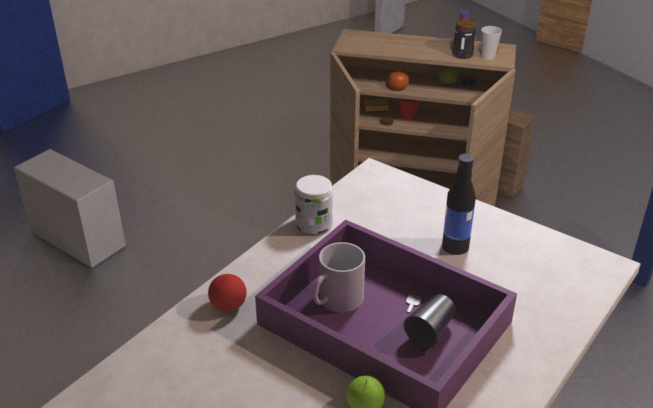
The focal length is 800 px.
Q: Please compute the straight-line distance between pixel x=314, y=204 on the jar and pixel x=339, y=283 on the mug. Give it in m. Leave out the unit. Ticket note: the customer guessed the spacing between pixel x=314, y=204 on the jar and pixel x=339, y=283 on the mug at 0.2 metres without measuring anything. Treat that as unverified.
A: 0.25
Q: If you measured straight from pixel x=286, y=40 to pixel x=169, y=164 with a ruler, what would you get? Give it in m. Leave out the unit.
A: 1.46
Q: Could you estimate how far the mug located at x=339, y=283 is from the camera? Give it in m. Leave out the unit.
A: 1.53
